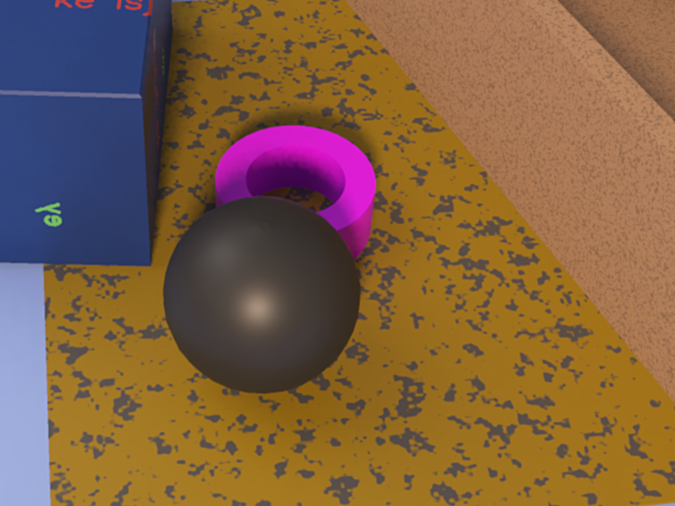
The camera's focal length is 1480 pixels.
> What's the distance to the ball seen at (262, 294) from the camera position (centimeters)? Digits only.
39.9
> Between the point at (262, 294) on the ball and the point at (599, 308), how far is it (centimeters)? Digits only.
12.4
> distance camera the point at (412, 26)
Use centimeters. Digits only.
52.5
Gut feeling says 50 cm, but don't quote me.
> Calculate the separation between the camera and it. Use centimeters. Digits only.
52.5
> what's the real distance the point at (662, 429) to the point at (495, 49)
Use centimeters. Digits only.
13.1
